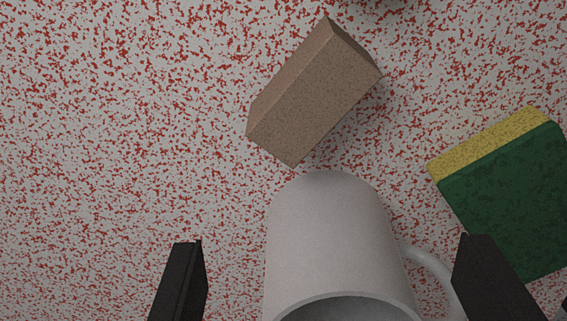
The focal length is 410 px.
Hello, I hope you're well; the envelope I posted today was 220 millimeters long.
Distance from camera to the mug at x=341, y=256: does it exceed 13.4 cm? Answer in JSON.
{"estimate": true}
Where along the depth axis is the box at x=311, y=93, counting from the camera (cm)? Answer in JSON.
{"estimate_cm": 19.2}
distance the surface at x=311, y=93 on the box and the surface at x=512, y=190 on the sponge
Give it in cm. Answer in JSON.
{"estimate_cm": 13.6}
